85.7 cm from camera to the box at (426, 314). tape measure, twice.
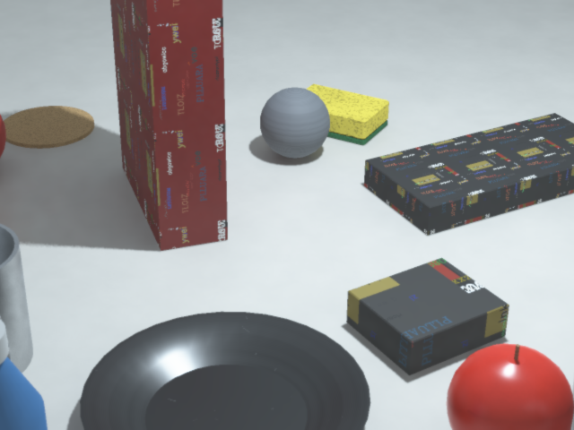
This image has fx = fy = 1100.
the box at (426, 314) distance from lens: 85.7 cm
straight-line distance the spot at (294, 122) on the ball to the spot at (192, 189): 18.2 cm
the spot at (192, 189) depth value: 97.7 cm
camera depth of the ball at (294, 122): 111.8 cm
